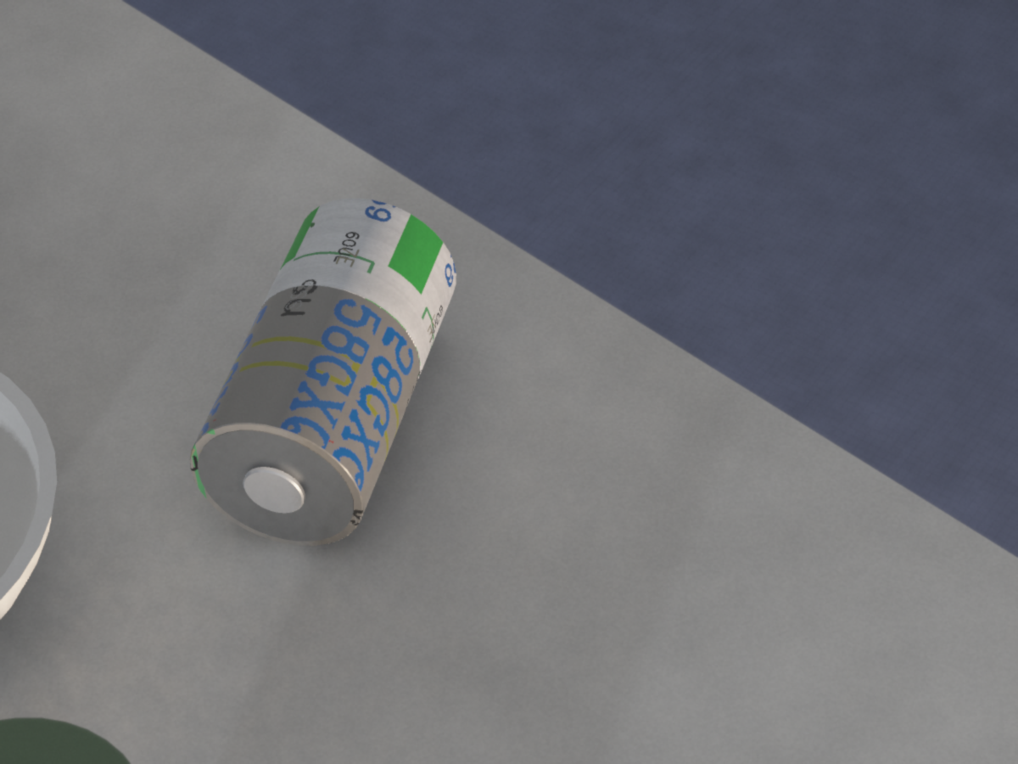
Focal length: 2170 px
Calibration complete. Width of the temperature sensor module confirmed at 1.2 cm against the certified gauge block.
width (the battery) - 3.2 cm.
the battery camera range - 38.9 cm.
